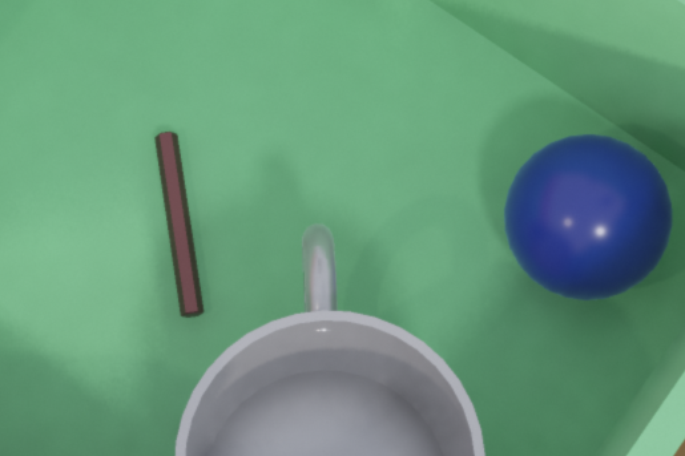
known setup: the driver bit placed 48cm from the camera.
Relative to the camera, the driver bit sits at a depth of 48cm.
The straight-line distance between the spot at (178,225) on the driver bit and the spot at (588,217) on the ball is 11.3cm.
